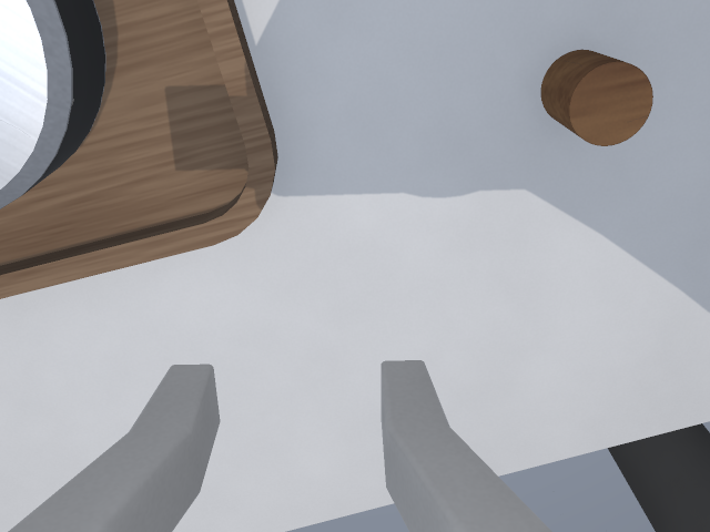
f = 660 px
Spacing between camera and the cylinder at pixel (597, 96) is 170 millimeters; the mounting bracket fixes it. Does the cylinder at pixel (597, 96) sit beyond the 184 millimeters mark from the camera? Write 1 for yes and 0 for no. 0
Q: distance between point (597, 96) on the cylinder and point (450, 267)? 72 millimeters
